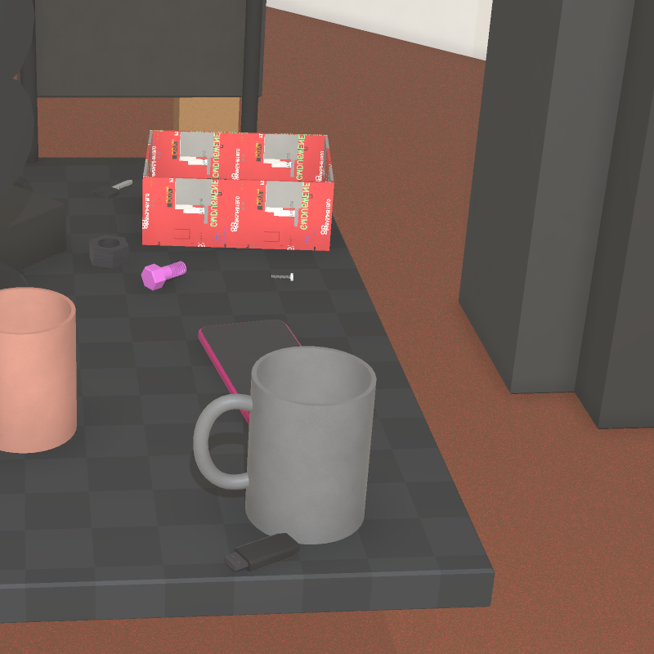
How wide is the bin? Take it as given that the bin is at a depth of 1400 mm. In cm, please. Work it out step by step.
Depth = 140.0 cm, as given
Opposite edges: (143, 186), (333, 193)
Apparent size = √((333 - 143)² + (193 - 186)²) = 190 px
Focal length ≈ 1560 px
Physical size = depth × apparent size / focal length = 140.0 × 190 / 1560 = 17.1 cm
